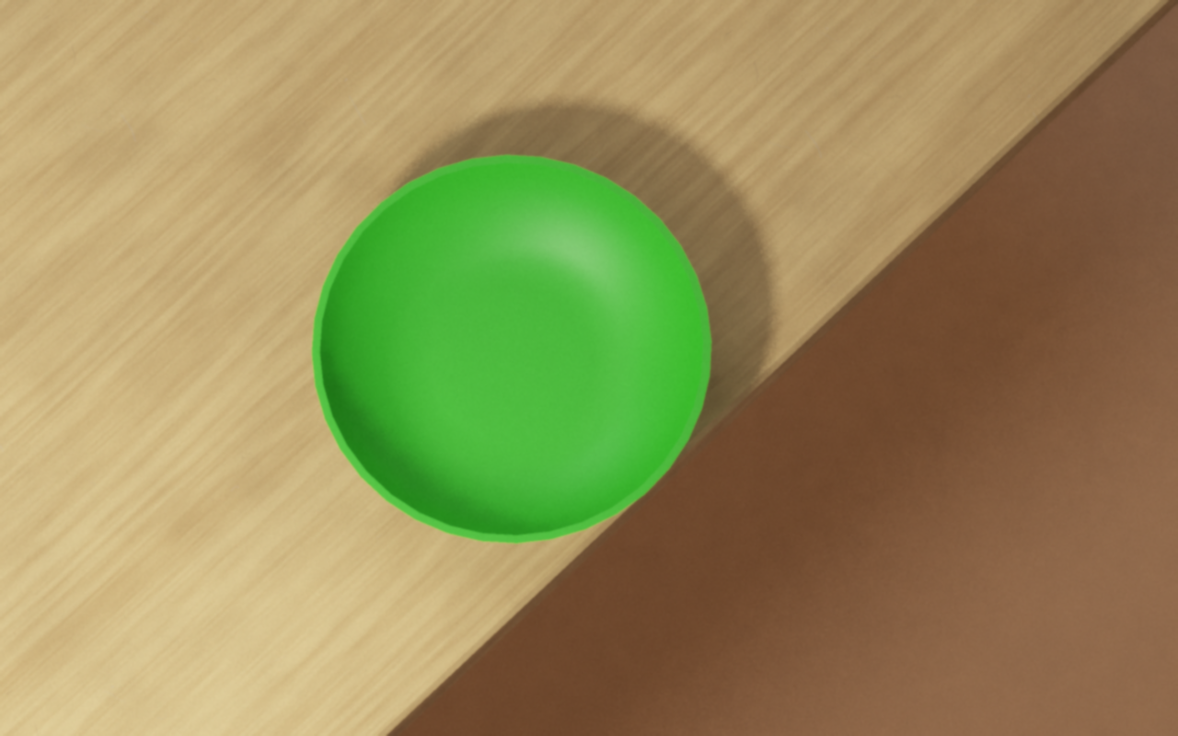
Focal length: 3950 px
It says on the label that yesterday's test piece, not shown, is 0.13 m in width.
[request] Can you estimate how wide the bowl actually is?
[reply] roughly 0.15 m
